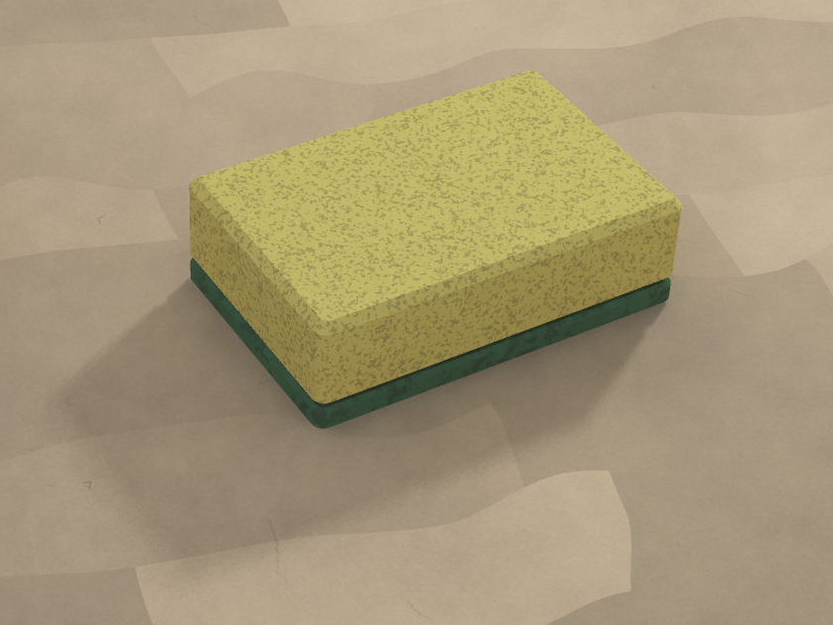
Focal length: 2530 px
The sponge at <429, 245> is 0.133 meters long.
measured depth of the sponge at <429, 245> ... 0.726 meters.
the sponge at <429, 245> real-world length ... 0.133 meters.
